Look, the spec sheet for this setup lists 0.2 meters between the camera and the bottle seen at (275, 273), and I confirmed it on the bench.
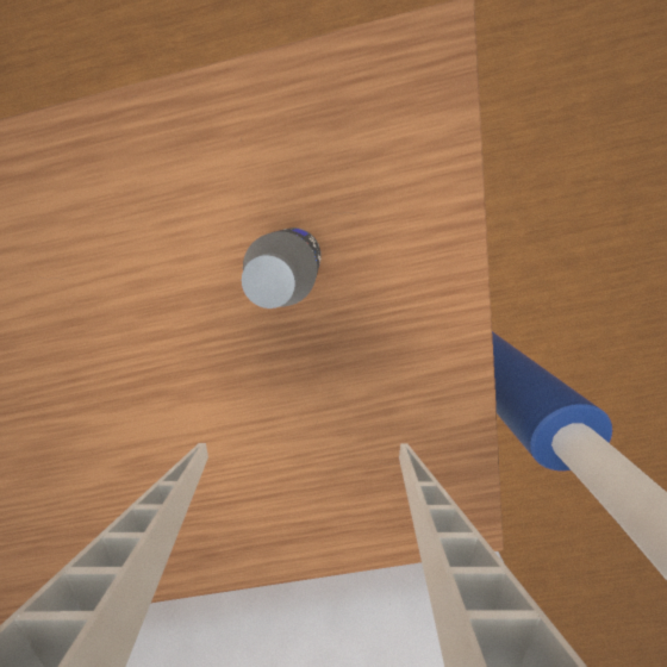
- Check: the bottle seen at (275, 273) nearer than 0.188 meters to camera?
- nope
